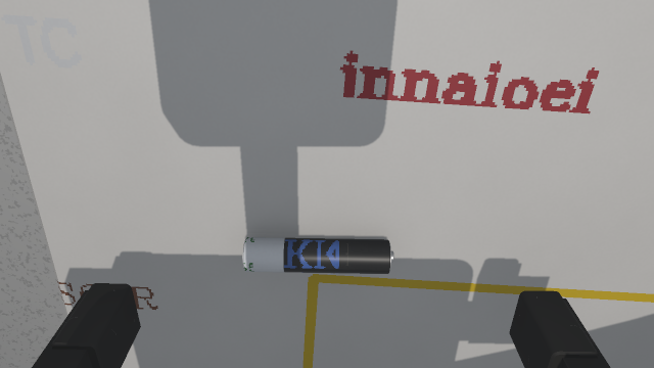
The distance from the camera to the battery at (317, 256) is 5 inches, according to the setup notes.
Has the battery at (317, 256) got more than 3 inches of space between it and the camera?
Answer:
Yes
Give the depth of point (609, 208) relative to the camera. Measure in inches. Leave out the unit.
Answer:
5
